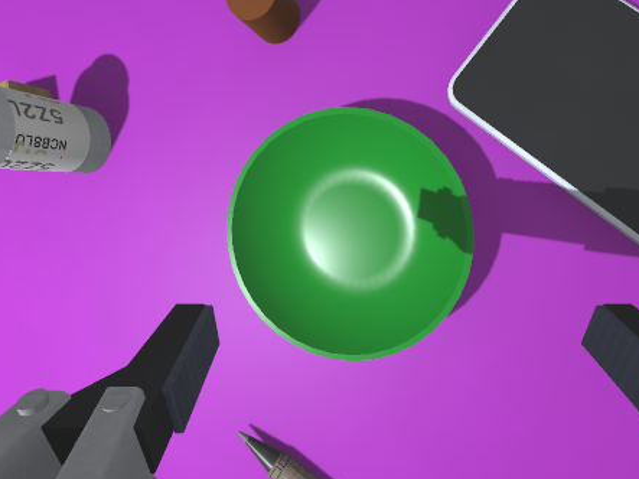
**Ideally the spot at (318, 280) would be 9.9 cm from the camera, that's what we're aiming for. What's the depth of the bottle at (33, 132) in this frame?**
20 cm

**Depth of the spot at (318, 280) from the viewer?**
20.4 cm

